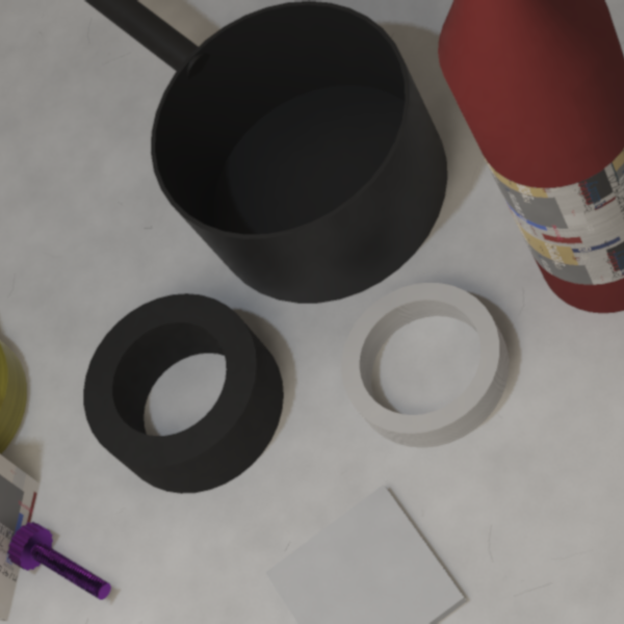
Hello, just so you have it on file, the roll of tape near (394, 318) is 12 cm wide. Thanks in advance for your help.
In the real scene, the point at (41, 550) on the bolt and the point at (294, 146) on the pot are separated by 39 cm, point to point.
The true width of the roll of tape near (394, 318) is 12 cm.
